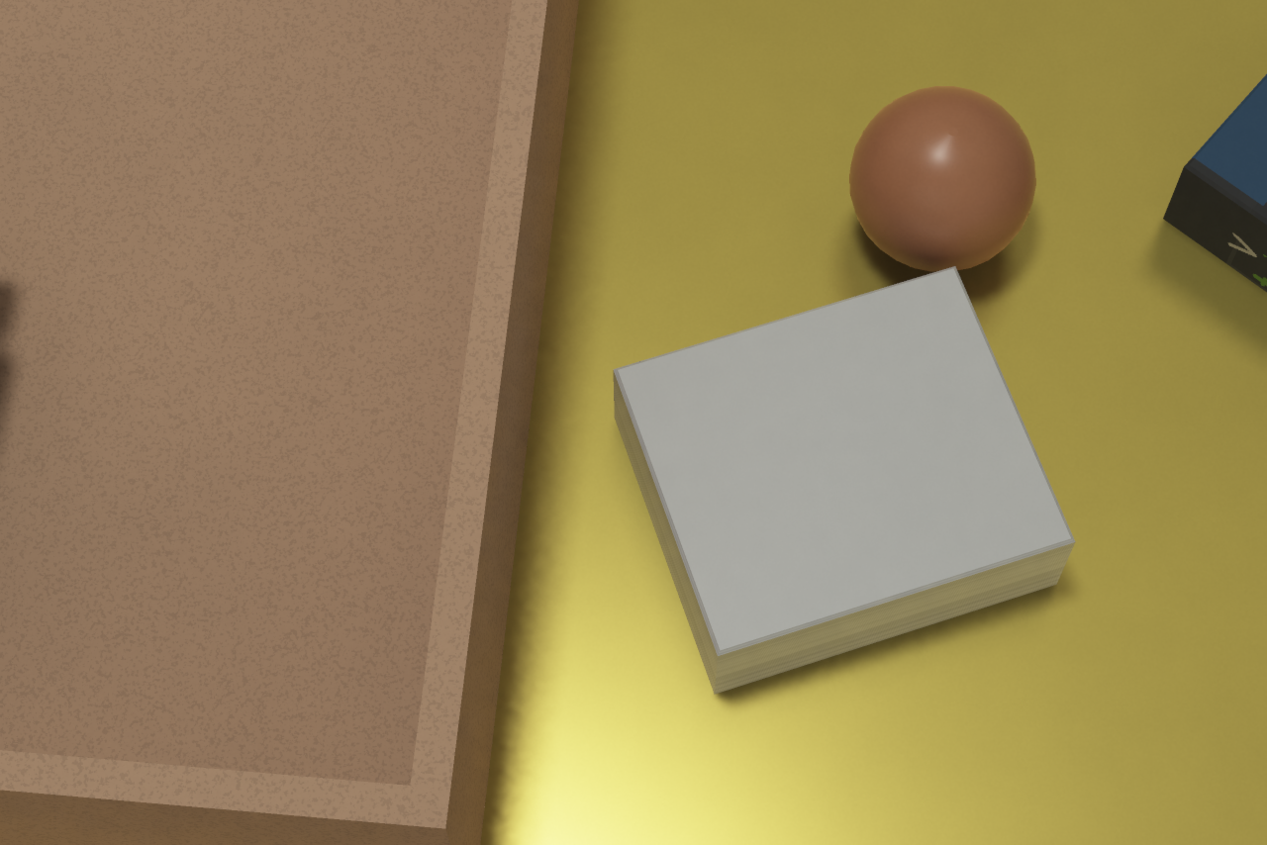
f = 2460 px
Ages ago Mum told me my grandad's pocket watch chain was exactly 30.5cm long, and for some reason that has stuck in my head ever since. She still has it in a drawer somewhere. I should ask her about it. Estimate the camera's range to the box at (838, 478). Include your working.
Actual span ~ 8.4 cm
Opposite edges: (656, 534), (1021, 417)
Span in the image = sqrt((1021 - 656)**2 + (534 - 417)**2) = 383 px
Depth = focal length * actual span / span in the image = 2460 * 8.4 / 383 = 54.0 cm
